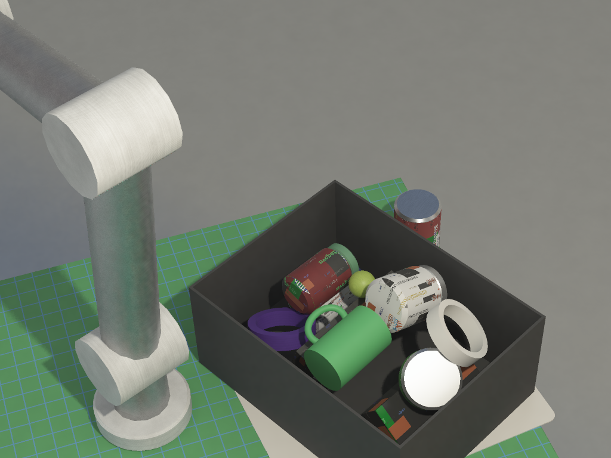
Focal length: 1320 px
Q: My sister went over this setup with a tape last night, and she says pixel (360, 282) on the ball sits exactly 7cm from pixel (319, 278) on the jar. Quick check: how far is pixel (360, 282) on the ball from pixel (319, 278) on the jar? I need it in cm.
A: 7cm
